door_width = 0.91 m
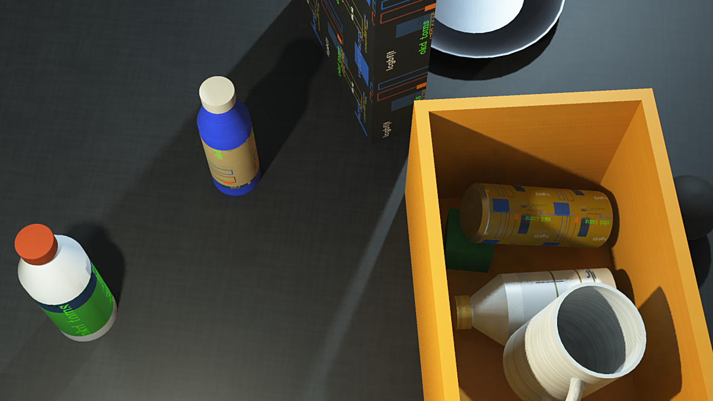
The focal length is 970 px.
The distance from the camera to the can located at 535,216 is 0.85 m.
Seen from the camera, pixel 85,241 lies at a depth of 0.94 m.
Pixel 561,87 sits 1.02 m from the camera.
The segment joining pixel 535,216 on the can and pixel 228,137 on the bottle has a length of 0.28 m.
